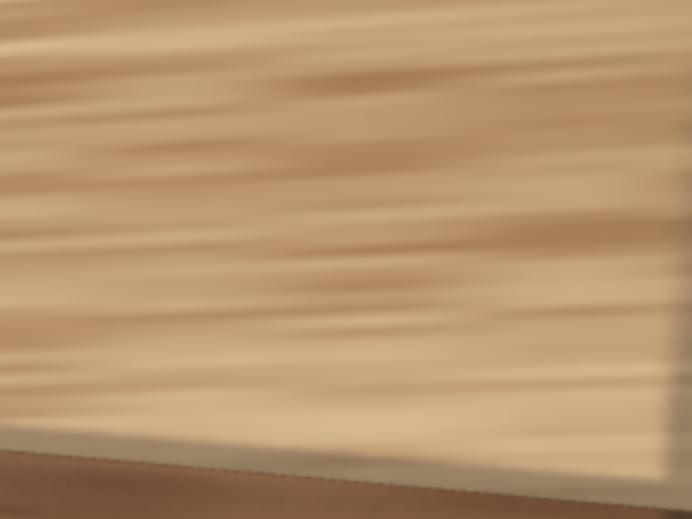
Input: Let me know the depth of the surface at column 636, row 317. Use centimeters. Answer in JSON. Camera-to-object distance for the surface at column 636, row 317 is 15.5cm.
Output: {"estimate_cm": 15.5}
